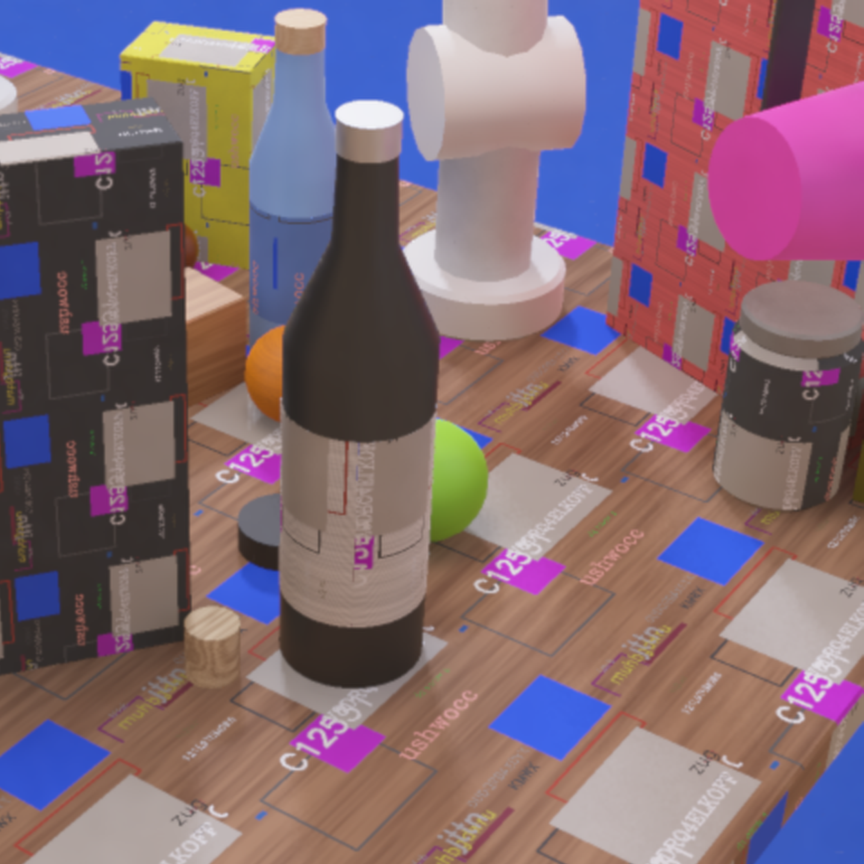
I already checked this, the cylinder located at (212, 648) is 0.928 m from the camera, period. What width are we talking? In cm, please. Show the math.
Distance from the camera ~ 92.8 cm (given)
Endpoints: (185, 648), (239, 648)
Apparent size = 239 - 185 = 54 px
Focal length ~ 2050 px
Real size = distance from the camera * apparent size / focal length = 92.8 * 54 / 2050 = 2.4 cm
